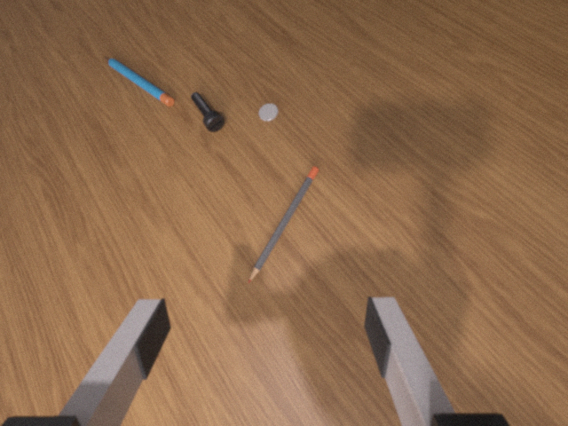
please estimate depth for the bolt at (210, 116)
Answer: 30.8 cm.
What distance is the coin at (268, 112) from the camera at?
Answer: 32 cm.
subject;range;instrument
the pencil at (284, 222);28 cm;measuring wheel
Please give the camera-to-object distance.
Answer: 28 cm.
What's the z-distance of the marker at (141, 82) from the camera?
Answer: 37 cm.
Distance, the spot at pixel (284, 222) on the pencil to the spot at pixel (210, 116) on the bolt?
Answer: 14.7 cm.
